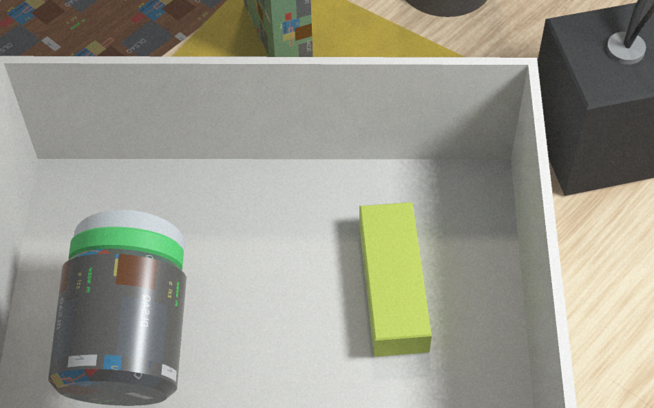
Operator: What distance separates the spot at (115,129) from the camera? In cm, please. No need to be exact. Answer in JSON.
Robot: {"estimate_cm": 96}
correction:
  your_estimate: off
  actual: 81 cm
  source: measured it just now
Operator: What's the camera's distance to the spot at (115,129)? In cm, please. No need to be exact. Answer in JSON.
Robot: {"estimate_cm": 81}
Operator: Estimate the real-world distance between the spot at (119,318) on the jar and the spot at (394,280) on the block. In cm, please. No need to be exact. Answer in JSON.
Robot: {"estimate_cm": 19}
